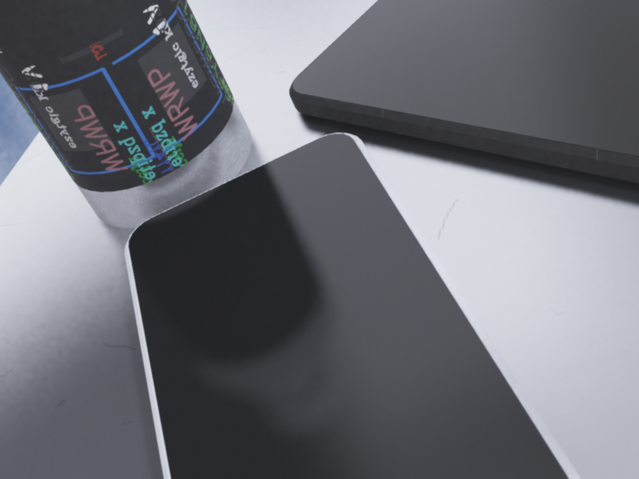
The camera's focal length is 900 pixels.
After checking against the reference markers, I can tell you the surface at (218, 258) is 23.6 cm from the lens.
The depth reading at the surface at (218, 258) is 23.6 cm.
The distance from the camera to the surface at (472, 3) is 28.7 cm.
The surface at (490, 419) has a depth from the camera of 17.1 cm.
